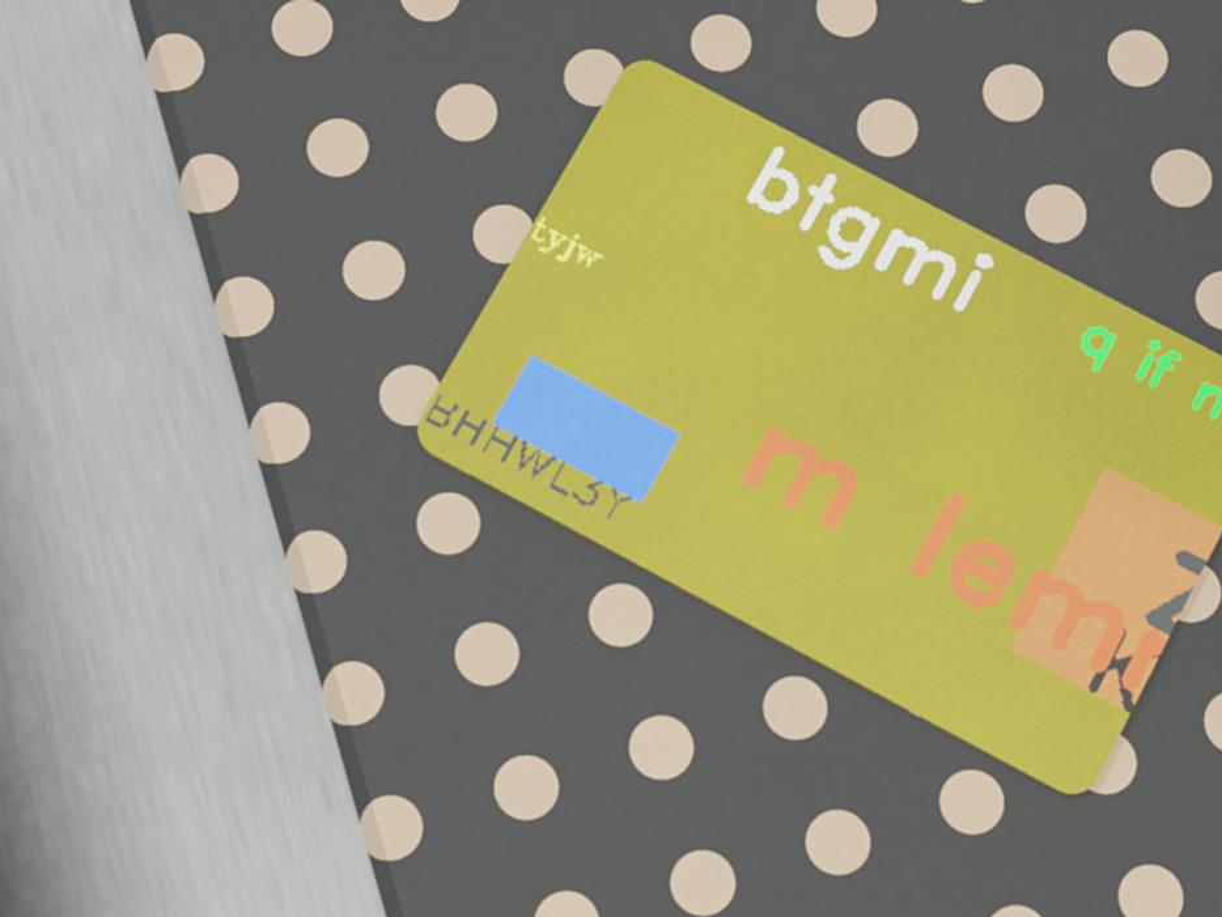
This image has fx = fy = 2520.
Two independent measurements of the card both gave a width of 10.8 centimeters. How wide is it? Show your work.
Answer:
Real size ≈ 10.8 cm (your figure)
So the width is 10.8 cm.
